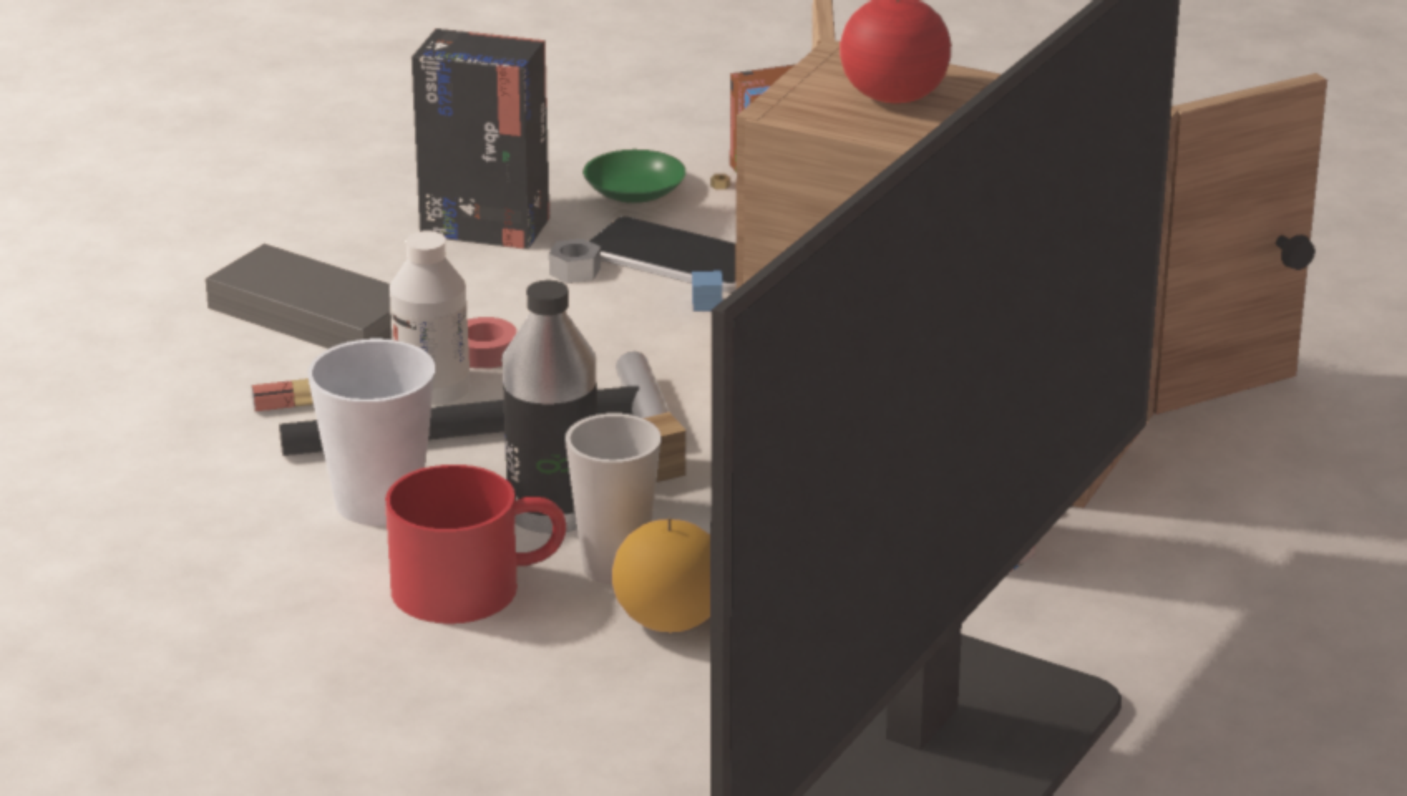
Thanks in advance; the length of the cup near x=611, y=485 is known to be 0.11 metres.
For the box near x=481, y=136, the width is 0.11 metres.
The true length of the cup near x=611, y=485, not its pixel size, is 0.11 metres.
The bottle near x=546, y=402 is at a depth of 2.4 metres.
